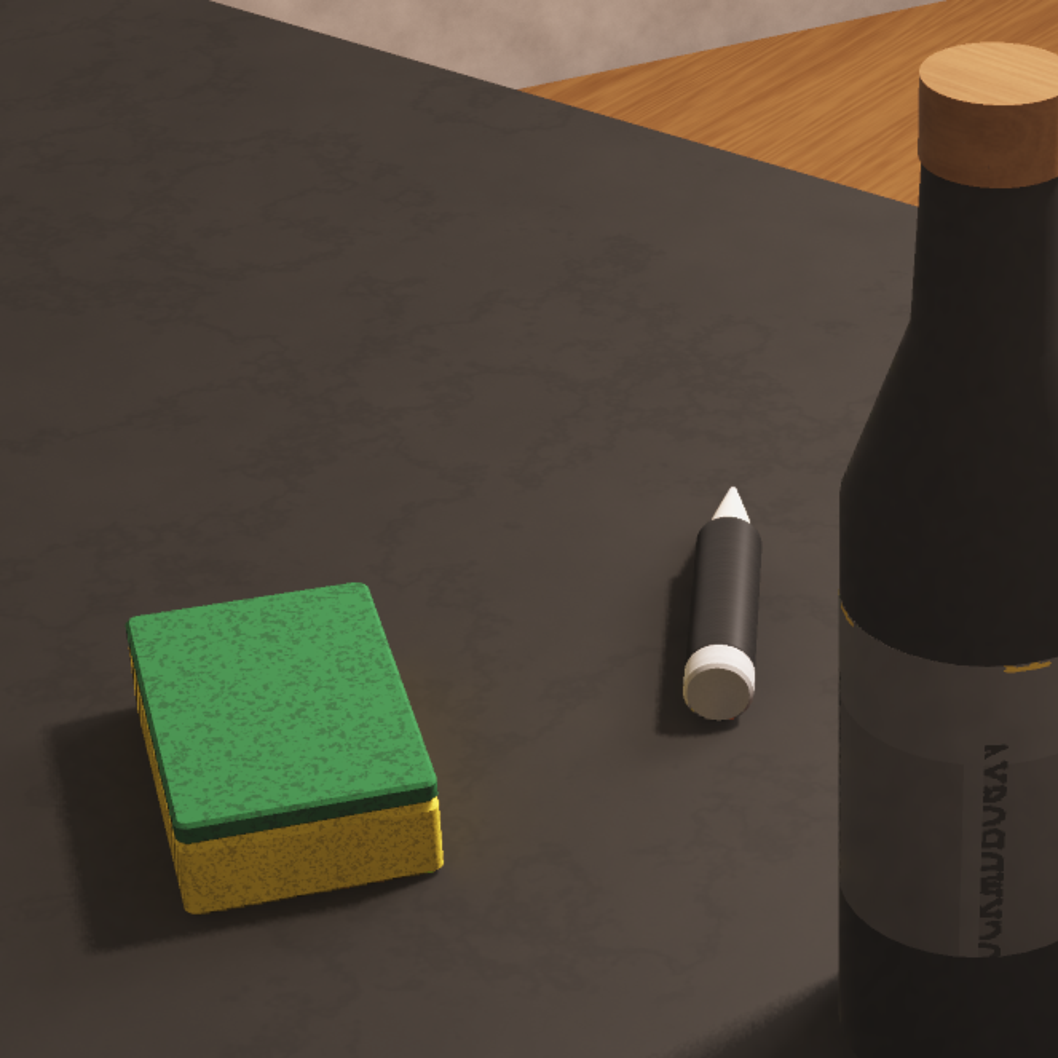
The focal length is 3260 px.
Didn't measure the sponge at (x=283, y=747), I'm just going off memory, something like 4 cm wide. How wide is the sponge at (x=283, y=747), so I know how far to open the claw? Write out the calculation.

Depth ~ 78.1 cm
Edges: (151, 768), (415, 720)
Size in the image = sqrt((415 - 151)**2 + (768 - 720)**2) = 268 px
Physical size = depth * size in the image / focal length = 78.1 * 268 / 3260 = 6.4 cm
